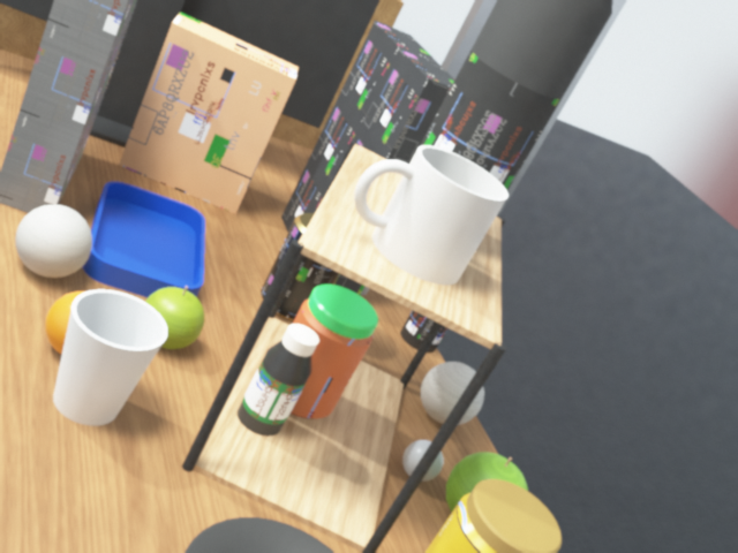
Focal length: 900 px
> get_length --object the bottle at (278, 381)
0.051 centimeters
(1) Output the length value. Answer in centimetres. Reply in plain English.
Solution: I think there's been a mix-up: it looks like 11 centimeters, not 0.051 centimeters.
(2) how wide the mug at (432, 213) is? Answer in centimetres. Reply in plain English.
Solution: Roughly 11 centimeters.
